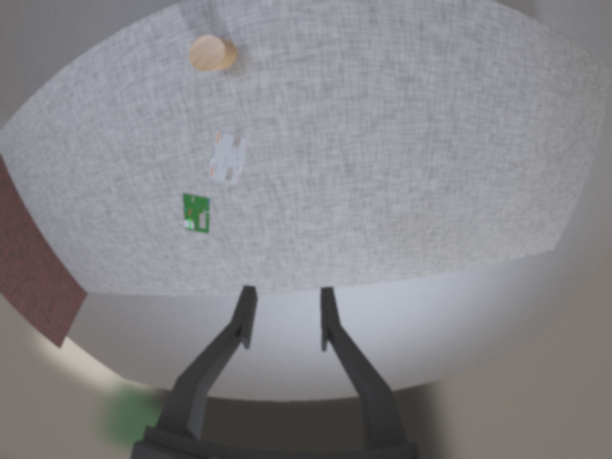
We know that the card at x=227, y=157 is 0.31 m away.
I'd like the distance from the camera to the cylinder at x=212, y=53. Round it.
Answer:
approximately 0.19 m
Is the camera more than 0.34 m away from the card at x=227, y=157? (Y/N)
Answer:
N
